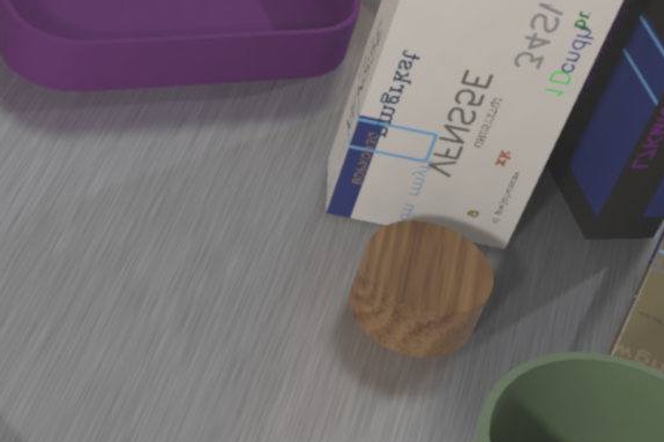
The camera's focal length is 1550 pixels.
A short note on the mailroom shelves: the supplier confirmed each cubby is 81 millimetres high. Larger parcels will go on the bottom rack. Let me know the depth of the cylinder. About 629 millimetres
